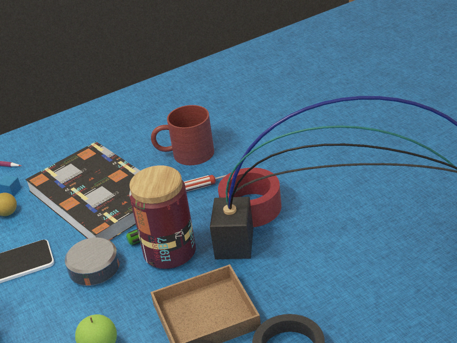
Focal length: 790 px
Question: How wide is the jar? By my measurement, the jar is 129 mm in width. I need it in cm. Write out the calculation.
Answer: Actual span = 12.9 cm (your figure)
So the width is 12.9 cm.
